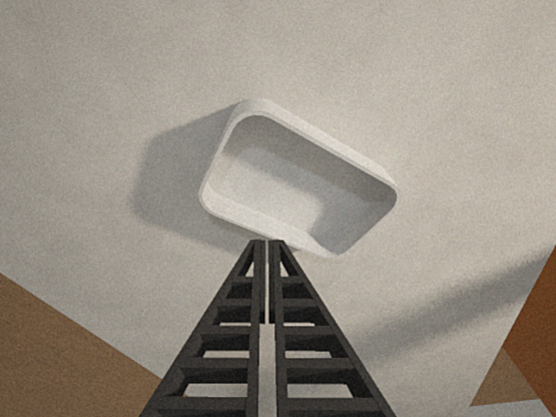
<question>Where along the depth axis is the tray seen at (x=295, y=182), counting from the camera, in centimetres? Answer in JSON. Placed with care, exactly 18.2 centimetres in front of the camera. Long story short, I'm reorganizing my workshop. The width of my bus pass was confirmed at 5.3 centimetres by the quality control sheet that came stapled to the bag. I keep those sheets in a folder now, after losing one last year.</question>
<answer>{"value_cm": 18.2}</answer>
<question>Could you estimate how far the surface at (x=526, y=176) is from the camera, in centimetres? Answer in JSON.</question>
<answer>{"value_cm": 19.5}</answer>
